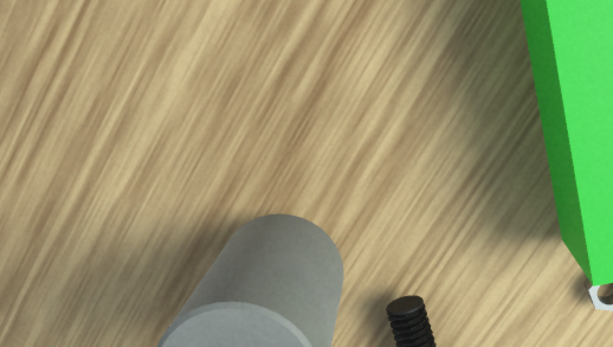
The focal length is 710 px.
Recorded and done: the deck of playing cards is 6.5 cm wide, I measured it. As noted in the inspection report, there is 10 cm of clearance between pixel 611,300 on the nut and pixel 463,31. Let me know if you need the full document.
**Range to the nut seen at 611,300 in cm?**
about 22.3 cm

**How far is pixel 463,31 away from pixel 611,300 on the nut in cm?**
10 cm

